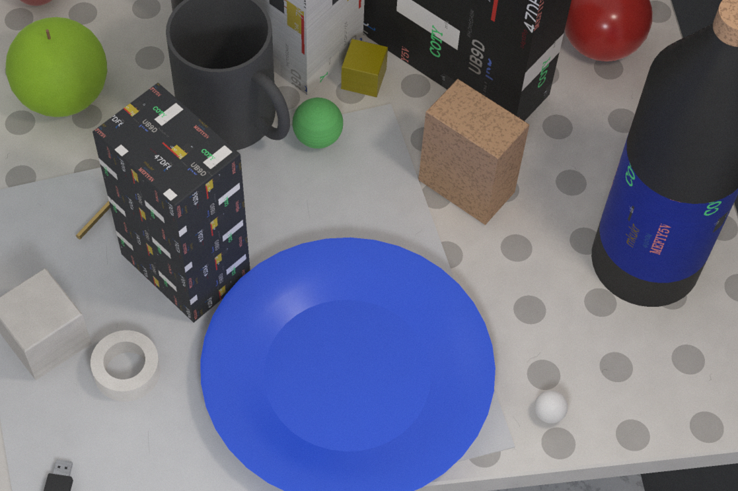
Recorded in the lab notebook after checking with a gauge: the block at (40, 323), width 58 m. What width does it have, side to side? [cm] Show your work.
58 m can't be right, so I'll go by the picture.
Depth ≈ 108.2 cm
Opposite edges: (8, 344), (72, 302)
Size in pixels = sqrt((72 - 8)^2 + (344 - 302)^2) = 77 px
Focal length ≈ 1440 px
Real size = depth * size in pixels / focal length = 108.2 * 77 / 1440 = 5.8 cm
